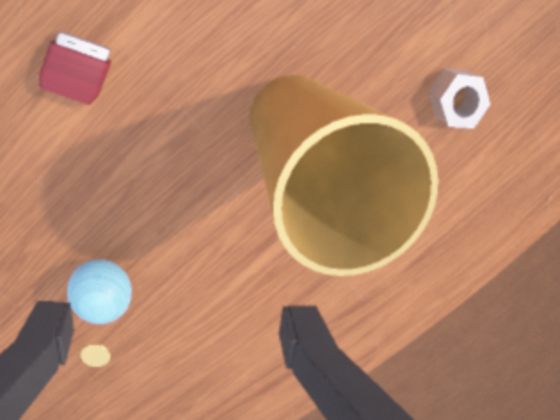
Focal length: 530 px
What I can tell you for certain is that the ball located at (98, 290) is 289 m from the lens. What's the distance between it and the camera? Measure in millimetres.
It looks closer to 289 mm, so I'd double-check that 289 m.

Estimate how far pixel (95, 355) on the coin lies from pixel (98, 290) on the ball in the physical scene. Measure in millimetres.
Close to 89 mm.

